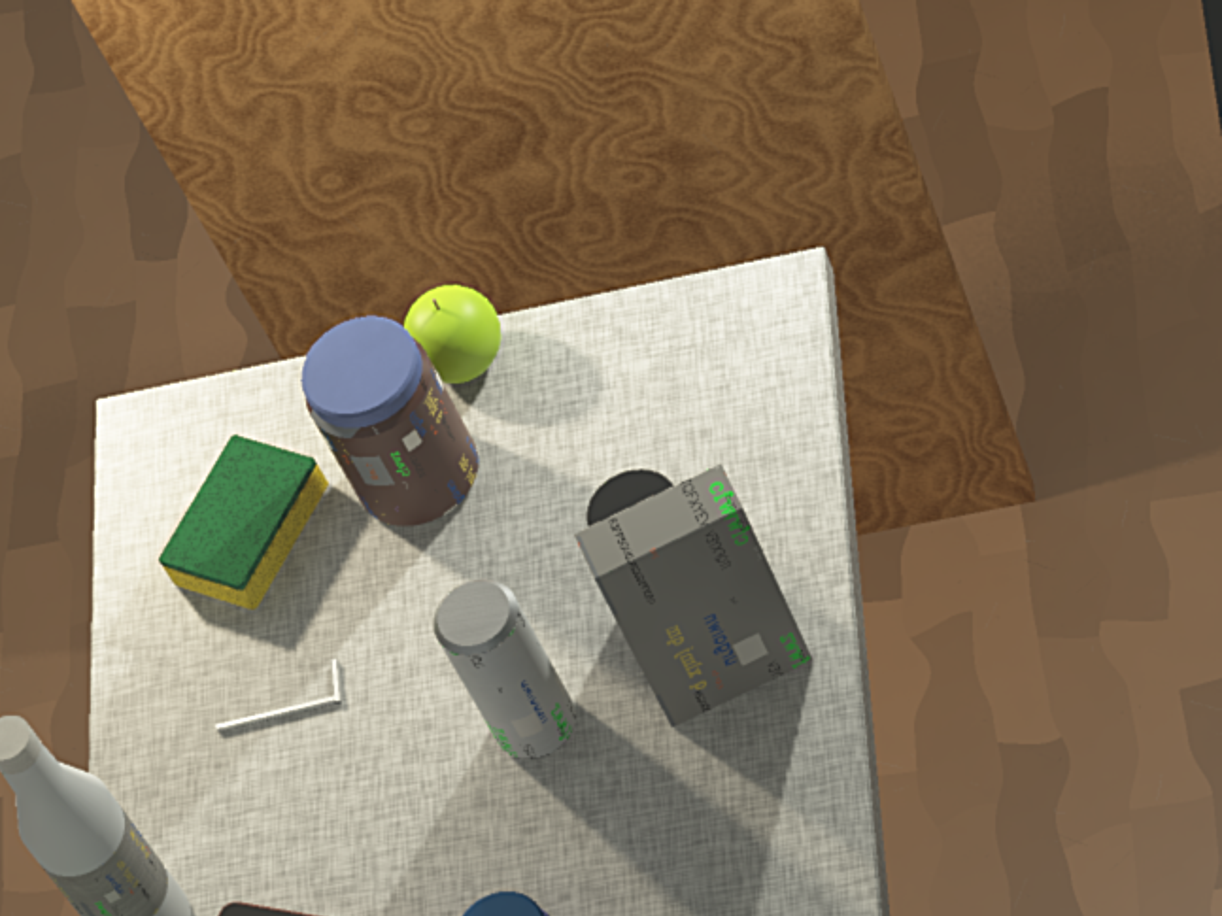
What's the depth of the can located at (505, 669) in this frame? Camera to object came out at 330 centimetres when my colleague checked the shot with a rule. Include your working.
Distance from the camera = 330.0 cm (as stated)
Answer: 330.0 cm
